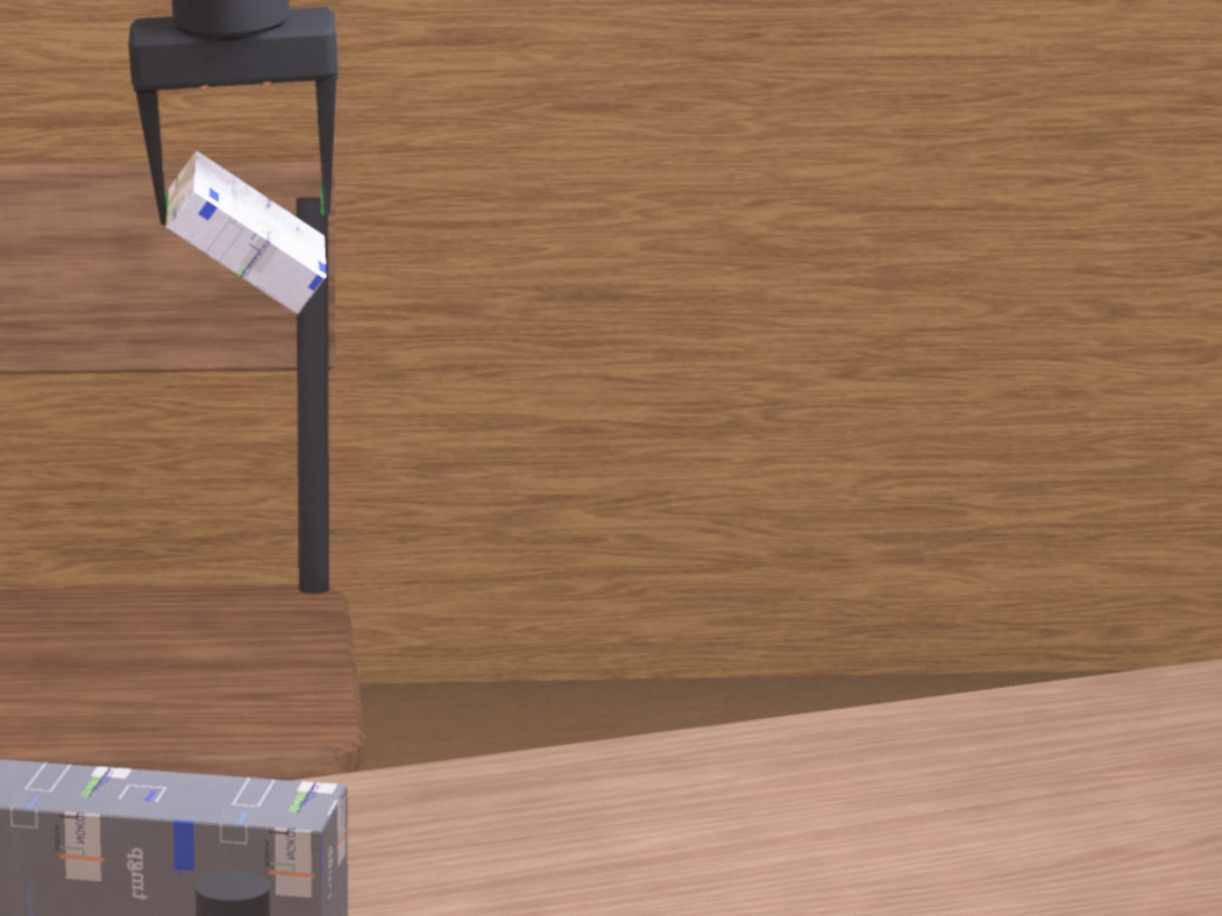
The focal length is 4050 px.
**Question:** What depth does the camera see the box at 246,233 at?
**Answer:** 2.2 m

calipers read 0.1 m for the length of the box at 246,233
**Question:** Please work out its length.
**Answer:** 0.1 m

